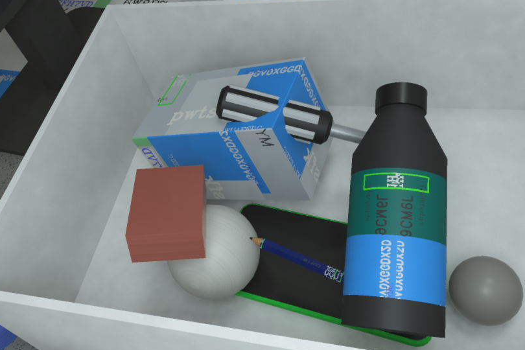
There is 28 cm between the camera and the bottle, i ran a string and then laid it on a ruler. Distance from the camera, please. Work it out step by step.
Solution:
Depth = 28.0 cm, as given
Answer: 28.0 cm
